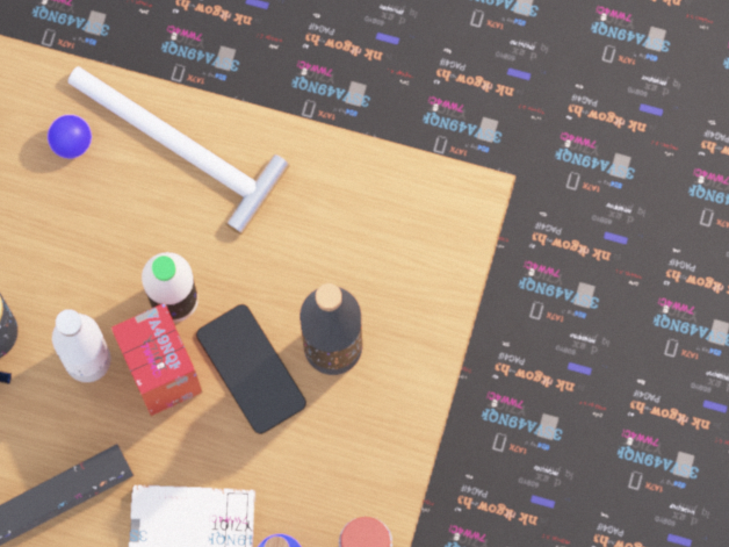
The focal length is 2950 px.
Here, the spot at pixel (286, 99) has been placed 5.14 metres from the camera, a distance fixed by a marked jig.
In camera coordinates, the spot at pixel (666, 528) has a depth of 4.97 metres.
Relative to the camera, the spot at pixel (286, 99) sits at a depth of 5.14 metres.
